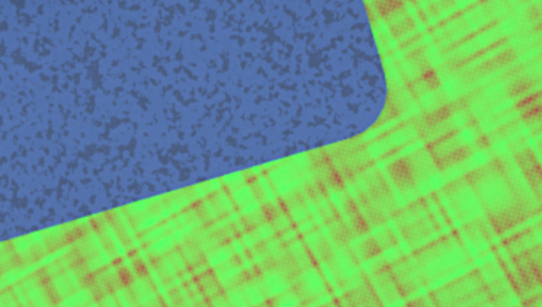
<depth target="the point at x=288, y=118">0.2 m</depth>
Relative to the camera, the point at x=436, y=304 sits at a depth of 0.2 m.
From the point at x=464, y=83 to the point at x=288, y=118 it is 0.04 m.
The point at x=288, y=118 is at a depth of 0.2 m.
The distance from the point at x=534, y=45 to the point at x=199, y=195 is 0.07 m.
